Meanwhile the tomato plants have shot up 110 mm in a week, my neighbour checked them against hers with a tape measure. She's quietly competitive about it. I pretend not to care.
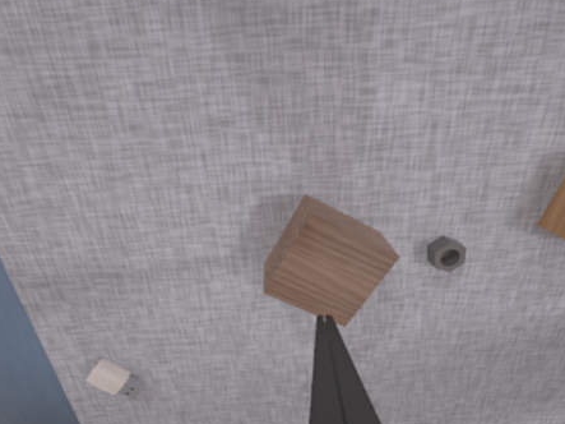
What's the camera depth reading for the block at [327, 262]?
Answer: 134 mm
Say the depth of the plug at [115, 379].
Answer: 179 mm
